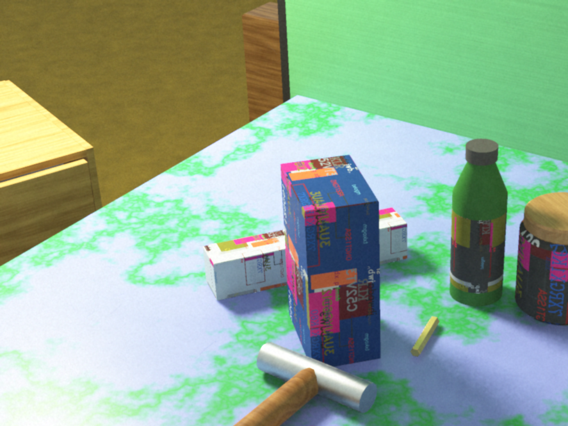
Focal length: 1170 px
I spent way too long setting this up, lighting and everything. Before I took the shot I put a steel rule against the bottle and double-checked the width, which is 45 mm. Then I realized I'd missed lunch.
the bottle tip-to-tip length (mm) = 145
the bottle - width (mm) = 45
